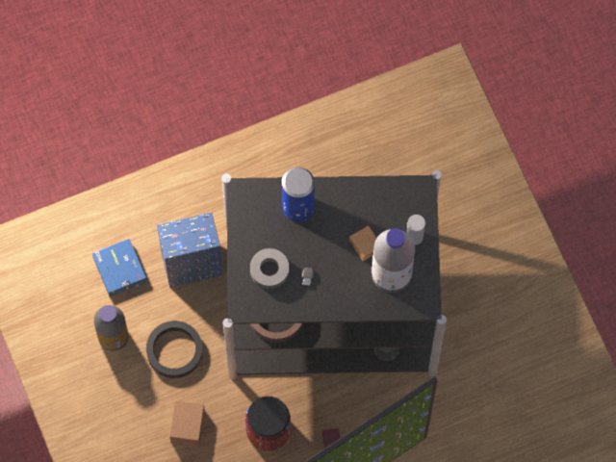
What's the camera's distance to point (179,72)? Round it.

Approximately 554 centimeters

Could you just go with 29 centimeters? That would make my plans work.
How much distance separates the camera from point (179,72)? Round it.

Approximately 554 centimeters

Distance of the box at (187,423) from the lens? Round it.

Approximately 462 centimeters

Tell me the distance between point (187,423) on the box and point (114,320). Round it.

Approximately 23 centimeters

